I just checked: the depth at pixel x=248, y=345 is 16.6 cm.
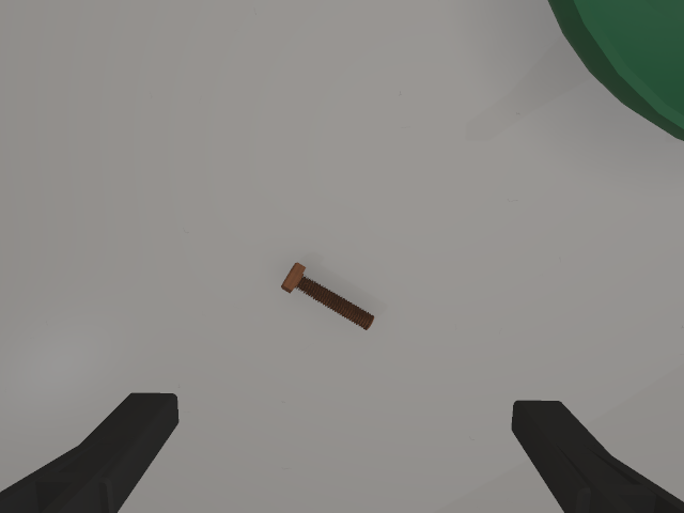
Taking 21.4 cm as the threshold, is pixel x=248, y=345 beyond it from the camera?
no

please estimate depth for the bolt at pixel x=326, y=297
15.5 cm

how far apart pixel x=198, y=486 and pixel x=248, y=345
6.5 cm

